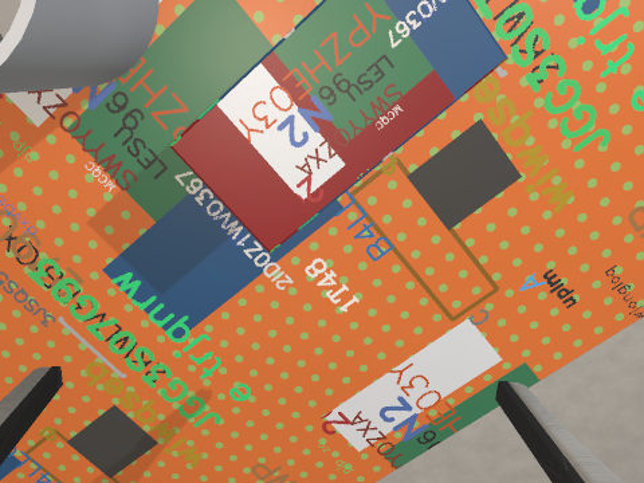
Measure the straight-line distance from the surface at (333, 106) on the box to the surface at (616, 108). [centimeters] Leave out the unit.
14.6
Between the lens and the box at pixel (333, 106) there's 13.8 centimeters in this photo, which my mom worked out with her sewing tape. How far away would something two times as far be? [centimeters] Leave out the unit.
27.6
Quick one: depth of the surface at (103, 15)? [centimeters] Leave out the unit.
14
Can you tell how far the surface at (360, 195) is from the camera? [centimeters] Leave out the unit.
22.4
